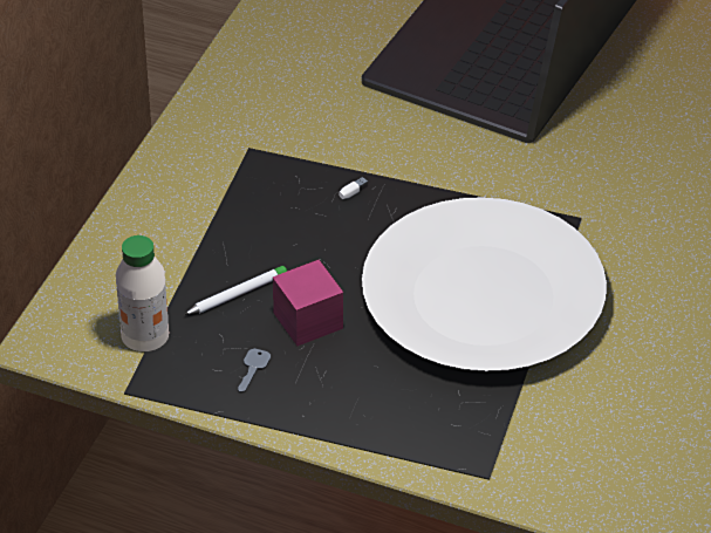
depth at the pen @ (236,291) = 8 feet.
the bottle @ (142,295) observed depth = 7.7 feet.
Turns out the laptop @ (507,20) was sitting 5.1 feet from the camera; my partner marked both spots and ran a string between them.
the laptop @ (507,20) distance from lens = 5.1 feet.
